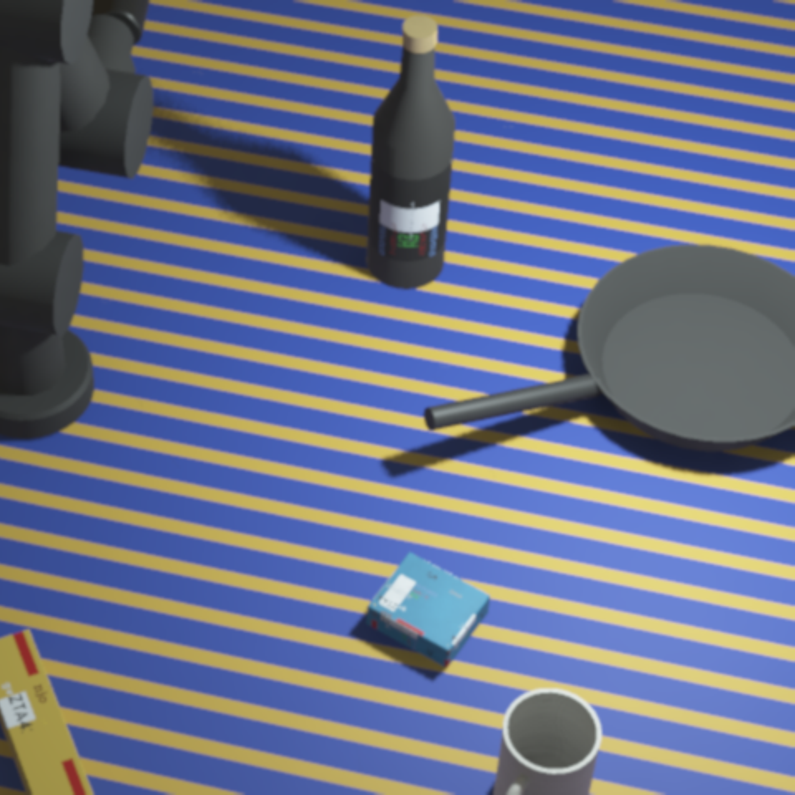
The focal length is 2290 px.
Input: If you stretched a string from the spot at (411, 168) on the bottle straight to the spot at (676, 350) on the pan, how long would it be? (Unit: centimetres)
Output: roughly 31 cm
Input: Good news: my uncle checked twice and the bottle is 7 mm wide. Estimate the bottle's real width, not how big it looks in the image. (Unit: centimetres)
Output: It looks closer to 7 cm, so I'd double-check that 7 mm.
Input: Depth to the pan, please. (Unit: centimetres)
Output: roughly 215 cm
